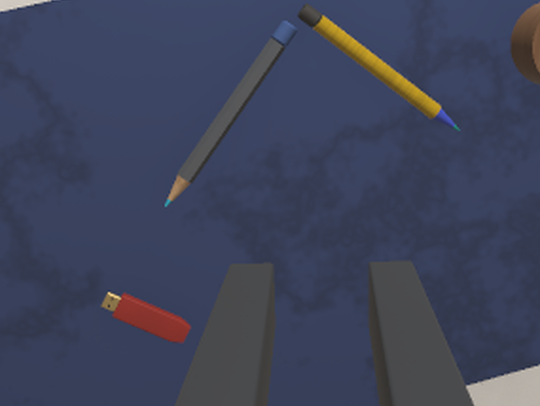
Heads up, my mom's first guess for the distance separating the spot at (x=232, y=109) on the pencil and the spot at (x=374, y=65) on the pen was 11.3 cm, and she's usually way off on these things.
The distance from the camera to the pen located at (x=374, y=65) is 39.5 cm.
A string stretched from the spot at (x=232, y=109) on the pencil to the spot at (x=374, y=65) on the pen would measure 7.2 cm.
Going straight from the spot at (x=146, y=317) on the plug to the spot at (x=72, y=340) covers 3.9 cm.
